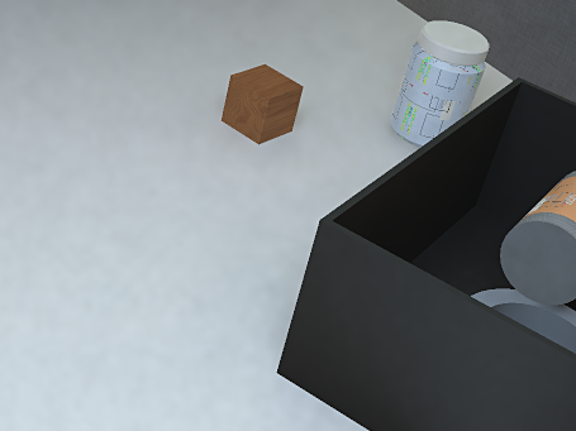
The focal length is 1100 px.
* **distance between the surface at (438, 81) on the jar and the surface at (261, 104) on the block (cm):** 15.6
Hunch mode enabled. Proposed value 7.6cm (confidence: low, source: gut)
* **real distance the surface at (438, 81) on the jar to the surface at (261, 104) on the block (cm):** 15.6
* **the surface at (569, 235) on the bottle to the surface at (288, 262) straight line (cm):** 20.4
